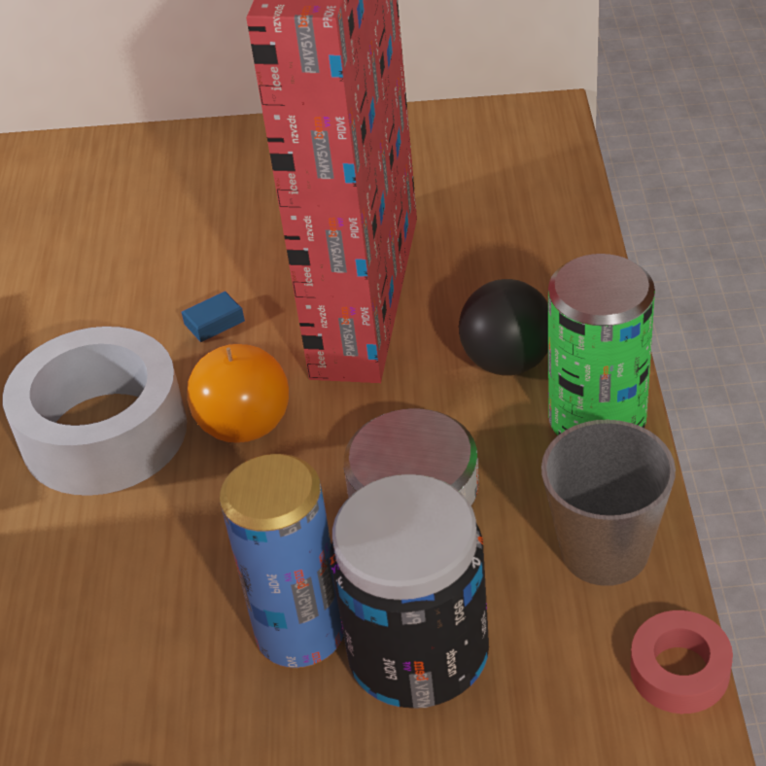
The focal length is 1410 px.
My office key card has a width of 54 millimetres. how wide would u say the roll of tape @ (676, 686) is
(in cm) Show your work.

Distance ≈ 79.3 cm
Edges: (630, 658), (731, 665)
Apparent size = √((731 − 630)² + (665 − 658)²) = 101 px
Real size = distance × apparent size / focal length = 79.3 × 101 / 1410 = 5.7 cm
